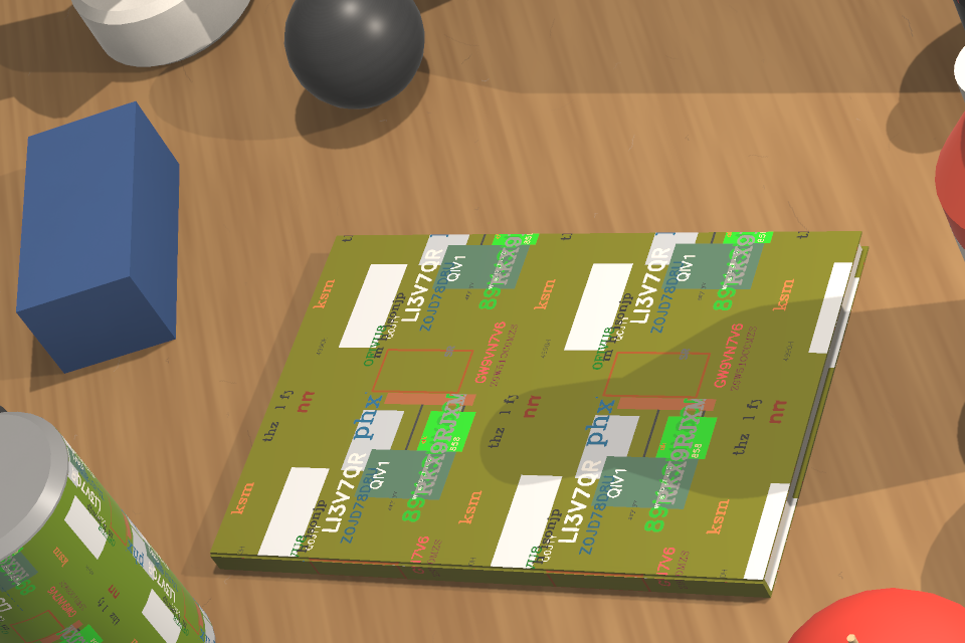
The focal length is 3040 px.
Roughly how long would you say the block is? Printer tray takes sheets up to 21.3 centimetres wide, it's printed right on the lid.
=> 10.7 centimetres.
